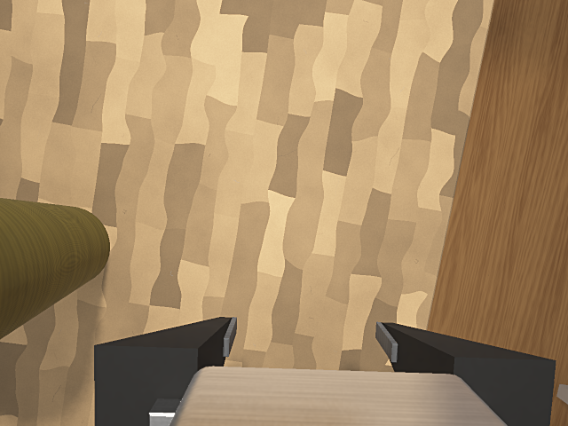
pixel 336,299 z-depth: 216 mm.
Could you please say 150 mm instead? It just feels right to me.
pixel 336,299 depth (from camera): 216 mm.
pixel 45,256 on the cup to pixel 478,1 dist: 313 mm.
